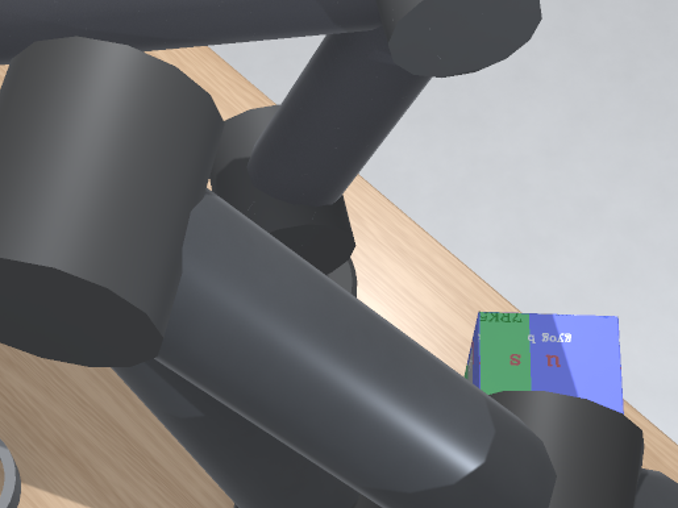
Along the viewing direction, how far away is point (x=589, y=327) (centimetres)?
102.3 cm
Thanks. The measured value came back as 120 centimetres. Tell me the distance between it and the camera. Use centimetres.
120 cm
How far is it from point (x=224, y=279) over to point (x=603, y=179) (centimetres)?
163.8 cm
